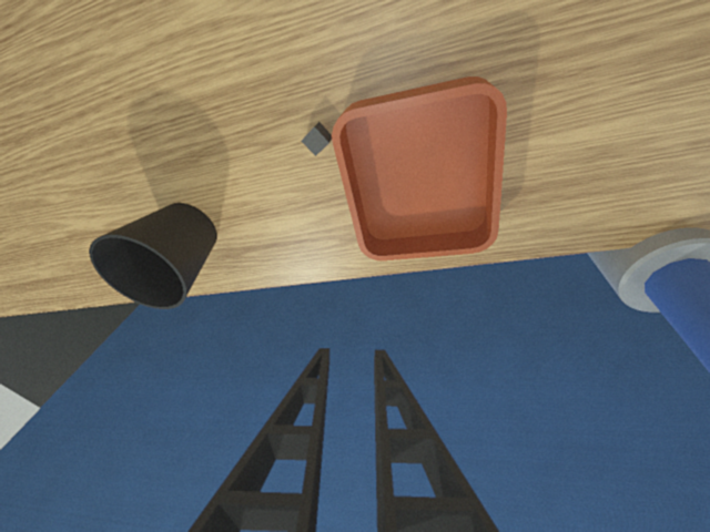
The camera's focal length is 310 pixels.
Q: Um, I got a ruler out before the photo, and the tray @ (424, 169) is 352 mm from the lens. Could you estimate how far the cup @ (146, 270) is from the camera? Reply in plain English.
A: The camera is 433 mm from the cup @ (146, 270).
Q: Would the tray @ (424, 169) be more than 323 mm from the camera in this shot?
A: yes
